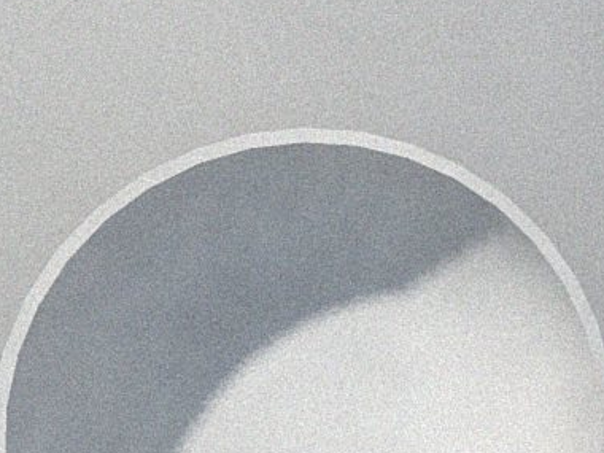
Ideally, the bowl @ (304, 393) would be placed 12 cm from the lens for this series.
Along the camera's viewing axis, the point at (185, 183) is 24 cm out.
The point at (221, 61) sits 26.9 cm from the camera.
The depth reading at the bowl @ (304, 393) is 27.3 cm.
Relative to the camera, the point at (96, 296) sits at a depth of 25.1 cm.
